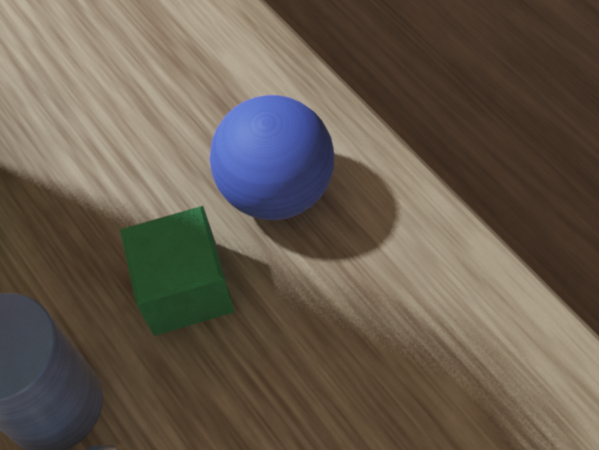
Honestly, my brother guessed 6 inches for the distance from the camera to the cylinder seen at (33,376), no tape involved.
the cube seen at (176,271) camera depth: 11 inches.
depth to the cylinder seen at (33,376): 10 inches.
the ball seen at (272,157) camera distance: 12 inches.
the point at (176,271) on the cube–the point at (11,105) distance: 4 inches.
